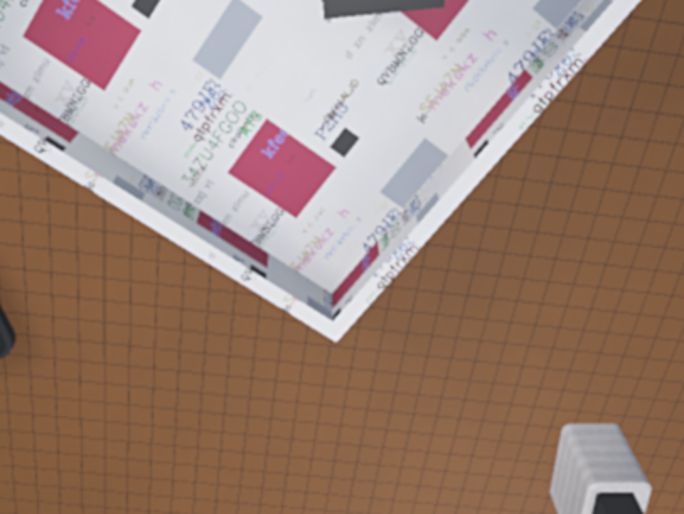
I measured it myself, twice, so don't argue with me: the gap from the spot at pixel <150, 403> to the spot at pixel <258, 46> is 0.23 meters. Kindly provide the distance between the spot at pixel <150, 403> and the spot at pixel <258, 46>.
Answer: From what you told me, 0.23 meters.
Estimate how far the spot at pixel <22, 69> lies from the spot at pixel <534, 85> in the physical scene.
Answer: Straight line: 0.24 meters.
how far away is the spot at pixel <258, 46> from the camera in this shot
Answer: The depth is 0.37 meters.
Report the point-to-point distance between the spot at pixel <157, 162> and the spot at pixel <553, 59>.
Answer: I get 0.2 meters.
